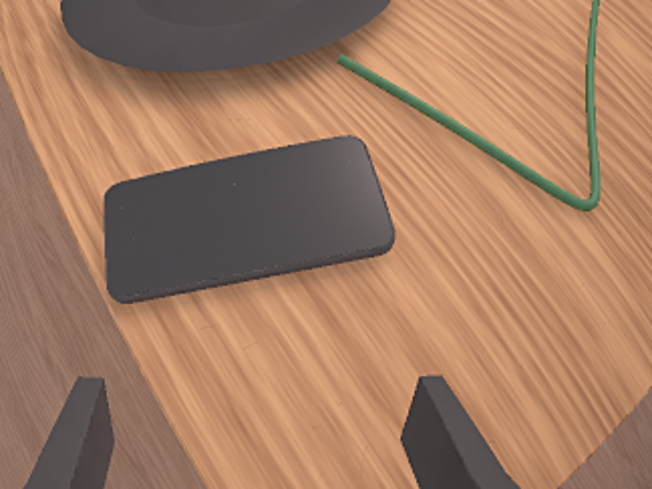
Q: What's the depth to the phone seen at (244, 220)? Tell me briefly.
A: Roughly 23cm from the viewpoint.
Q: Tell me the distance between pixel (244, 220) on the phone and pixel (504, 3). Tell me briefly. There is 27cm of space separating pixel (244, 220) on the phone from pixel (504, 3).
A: It's 27cm.
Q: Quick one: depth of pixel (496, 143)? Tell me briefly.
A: The depth is 26.6cm.
